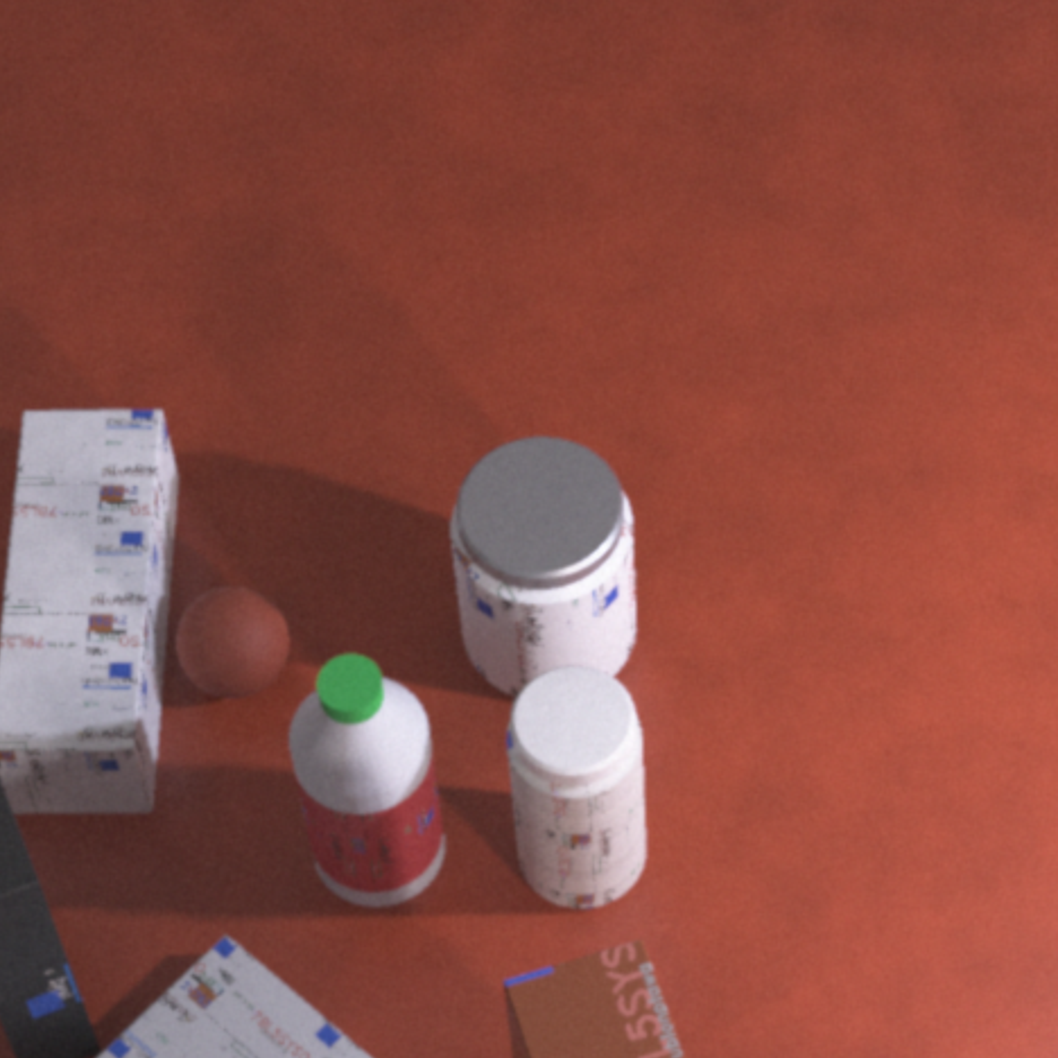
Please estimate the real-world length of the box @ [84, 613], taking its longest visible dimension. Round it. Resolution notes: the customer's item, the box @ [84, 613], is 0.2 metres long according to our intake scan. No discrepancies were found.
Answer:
0.2 metres
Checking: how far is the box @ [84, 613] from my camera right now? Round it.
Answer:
1.7 metres
